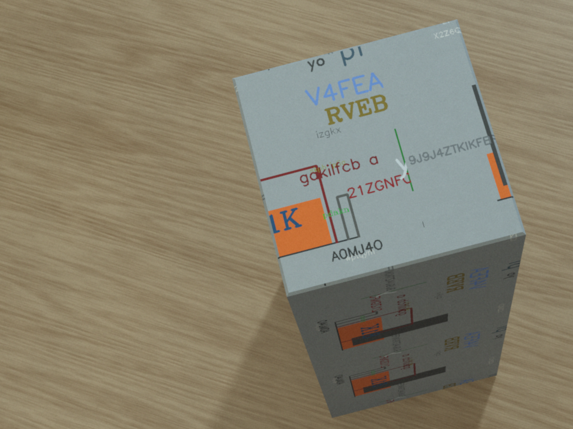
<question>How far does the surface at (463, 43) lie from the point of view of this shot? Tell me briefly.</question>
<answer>Looks like 40.4 centimeters.</answer>
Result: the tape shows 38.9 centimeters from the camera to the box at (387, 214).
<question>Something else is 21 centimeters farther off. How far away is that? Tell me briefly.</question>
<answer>It works out to 59.9 centimeters.</answer>
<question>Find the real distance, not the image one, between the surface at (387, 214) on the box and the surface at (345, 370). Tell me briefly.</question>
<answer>Straight line: 11.2 centimeters.</answer>
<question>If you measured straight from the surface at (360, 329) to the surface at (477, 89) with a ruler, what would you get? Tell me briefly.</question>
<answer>It comes to 8.8 centimeters.</answer>
